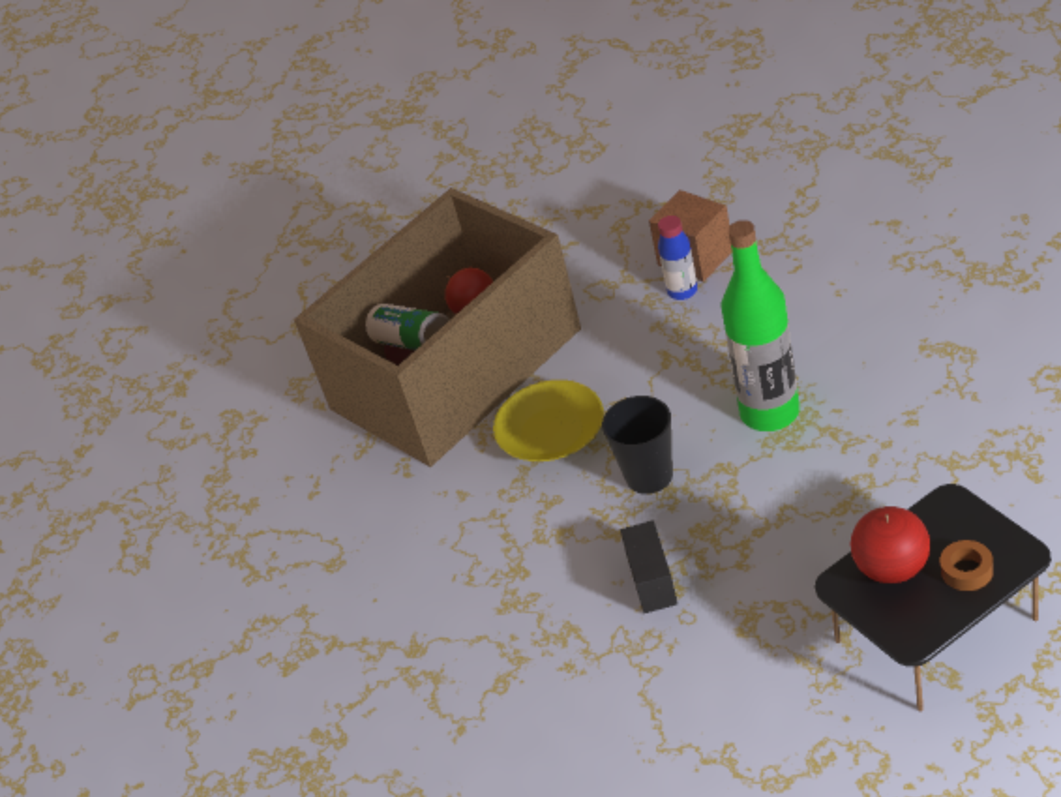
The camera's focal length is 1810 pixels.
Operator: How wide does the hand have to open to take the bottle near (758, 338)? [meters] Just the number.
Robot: 0.07
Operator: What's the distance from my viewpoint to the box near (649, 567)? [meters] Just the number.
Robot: 2.09
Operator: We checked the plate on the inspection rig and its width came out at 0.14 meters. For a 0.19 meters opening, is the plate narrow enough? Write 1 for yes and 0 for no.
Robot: 1
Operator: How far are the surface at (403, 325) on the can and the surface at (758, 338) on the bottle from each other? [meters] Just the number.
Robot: 0.47
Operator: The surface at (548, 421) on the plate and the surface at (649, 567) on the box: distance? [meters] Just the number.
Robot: 0.34
